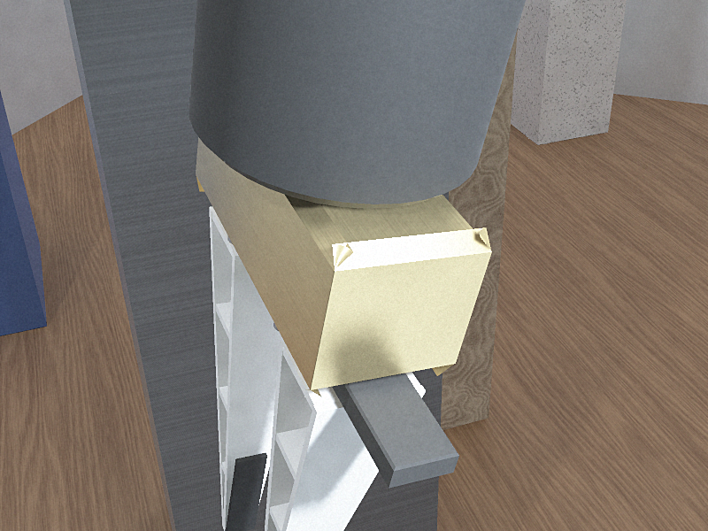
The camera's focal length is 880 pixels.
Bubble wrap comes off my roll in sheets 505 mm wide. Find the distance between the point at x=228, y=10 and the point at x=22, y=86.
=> 2649 mm
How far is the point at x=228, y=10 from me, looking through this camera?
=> 155 mm
